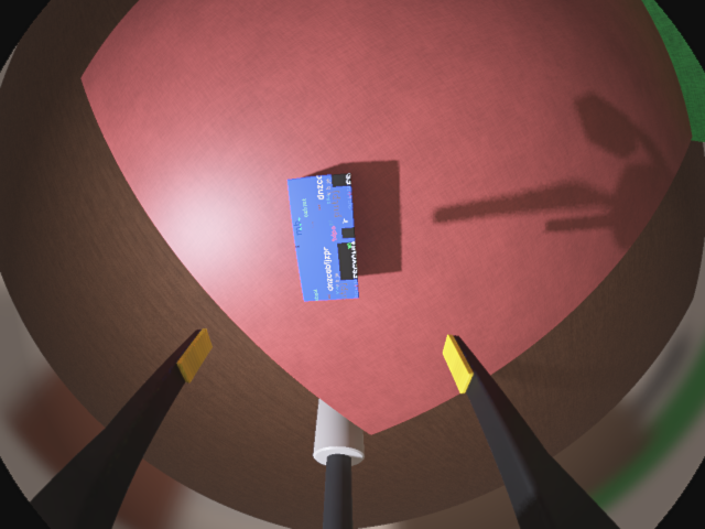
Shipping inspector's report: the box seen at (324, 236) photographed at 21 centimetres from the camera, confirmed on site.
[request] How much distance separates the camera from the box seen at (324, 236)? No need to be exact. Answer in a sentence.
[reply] You said it's 21 centimetres.
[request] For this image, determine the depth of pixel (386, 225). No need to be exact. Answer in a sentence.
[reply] The camera is 26 centimetres from pixel (386, 225).
